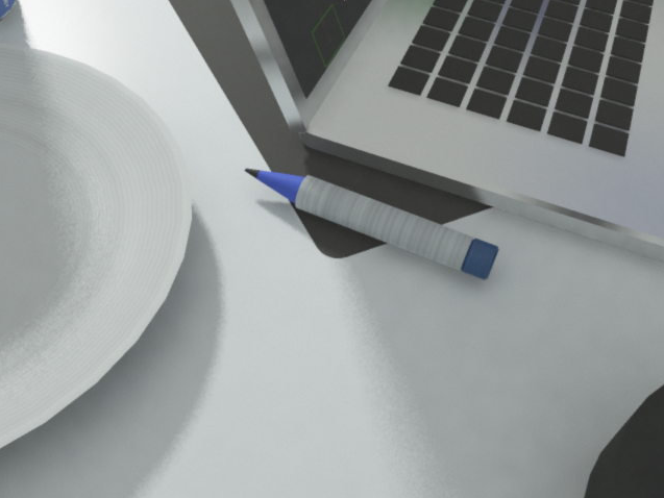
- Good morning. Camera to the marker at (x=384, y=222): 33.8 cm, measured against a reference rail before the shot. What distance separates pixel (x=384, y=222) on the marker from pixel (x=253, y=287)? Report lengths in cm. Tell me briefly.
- It comes to 6.7 cm.
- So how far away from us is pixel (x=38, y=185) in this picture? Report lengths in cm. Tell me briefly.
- That's 35 cm.
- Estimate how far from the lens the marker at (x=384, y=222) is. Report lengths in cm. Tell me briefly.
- No need to estimate: it's 33.8 cm.
